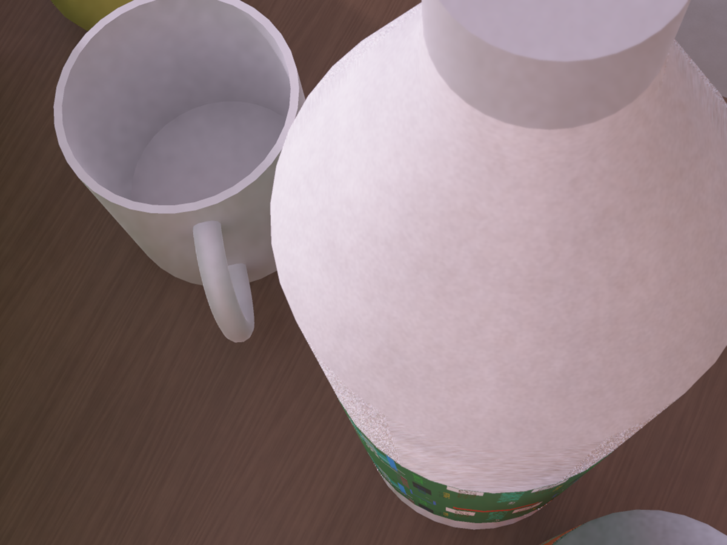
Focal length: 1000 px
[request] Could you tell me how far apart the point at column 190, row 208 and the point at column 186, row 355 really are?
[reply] Roughly 0.095 m.
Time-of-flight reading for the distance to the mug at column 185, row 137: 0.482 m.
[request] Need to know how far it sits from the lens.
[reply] 0.482 m.
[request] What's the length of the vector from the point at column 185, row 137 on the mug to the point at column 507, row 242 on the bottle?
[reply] Roughly 0.357 m.
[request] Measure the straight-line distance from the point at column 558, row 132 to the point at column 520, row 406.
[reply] Roughly 0.061 m.
